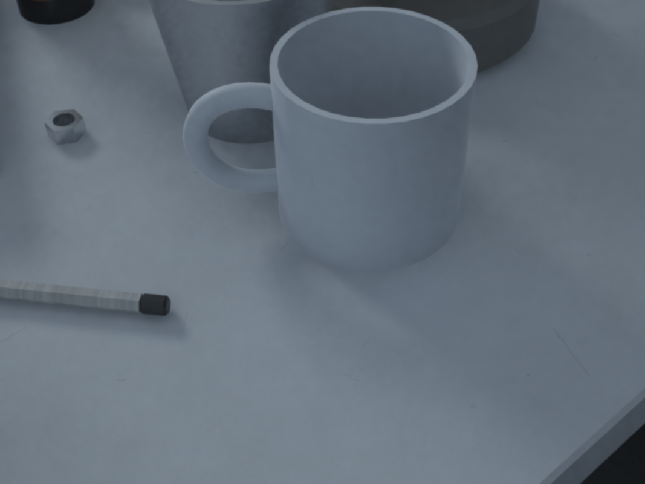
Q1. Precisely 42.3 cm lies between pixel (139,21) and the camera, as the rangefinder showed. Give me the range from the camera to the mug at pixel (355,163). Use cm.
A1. 27.5

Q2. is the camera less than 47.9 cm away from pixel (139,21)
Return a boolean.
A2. true

